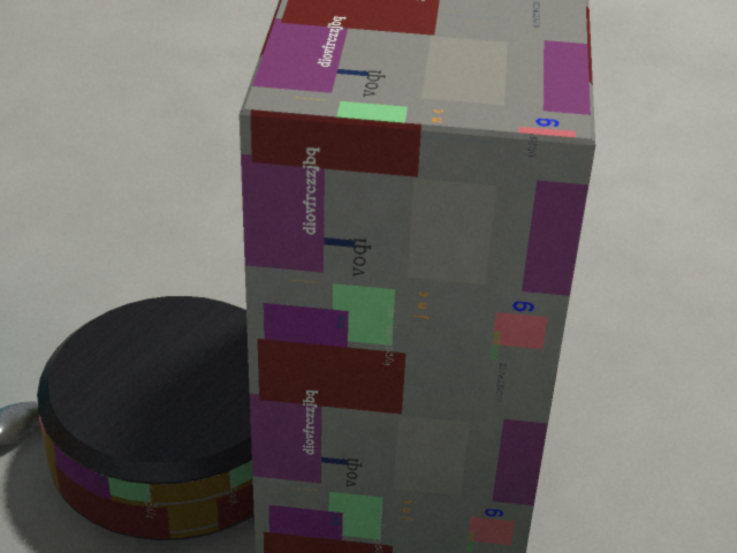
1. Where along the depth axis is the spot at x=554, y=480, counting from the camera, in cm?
Roughly 43.1 cm
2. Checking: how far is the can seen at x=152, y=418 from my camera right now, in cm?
Roughly 39.9 cm
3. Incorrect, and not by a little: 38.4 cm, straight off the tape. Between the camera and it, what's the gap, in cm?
38.4 cm
